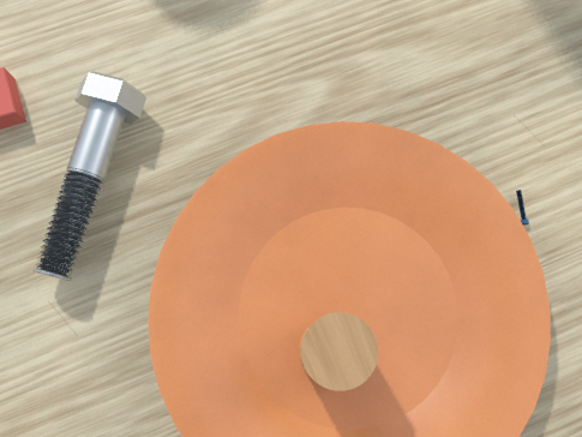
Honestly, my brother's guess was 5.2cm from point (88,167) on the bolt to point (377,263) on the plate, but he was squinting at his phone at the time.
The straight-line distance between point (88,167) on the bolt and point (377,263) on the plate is 15.8cm.
